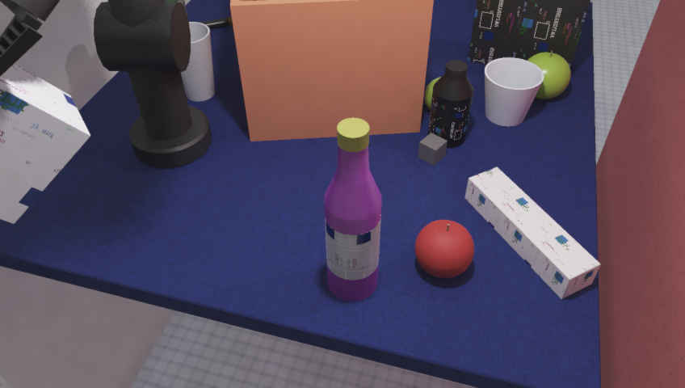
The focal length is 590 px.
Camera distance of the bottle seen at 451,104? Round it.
83 centimetres
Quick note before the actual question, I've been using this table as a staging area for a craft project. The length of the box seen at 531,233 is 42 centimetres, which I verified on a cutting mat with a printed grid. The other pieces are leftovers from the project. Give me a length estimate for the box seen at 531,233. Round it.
42 centimetres
